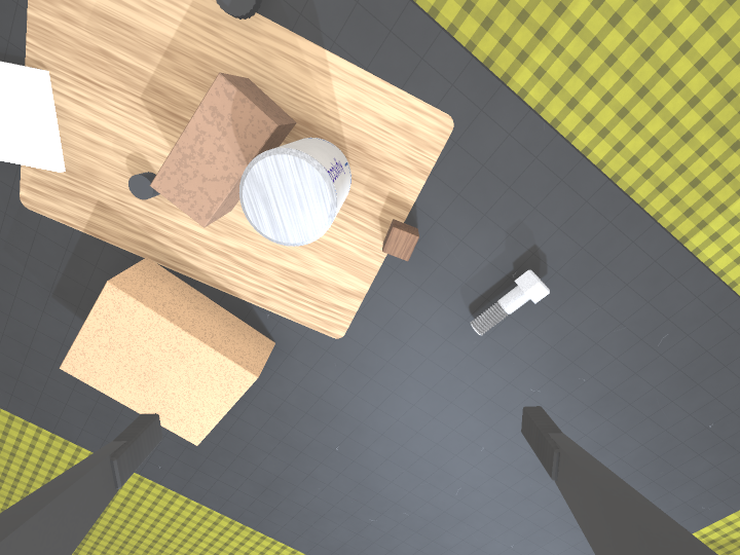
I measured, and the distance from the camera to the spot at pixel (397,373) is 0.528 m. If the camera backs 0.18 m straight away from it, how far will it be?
That comes to 0.708 m.

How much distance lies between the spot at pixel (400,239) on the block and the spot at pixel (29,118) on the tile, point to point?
It comes to 0.429 m.

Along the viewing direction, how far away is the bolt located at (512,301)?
The depth is 0.439 m.

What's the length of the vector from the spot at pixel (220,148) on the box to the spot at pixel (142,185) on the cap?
0.139 m

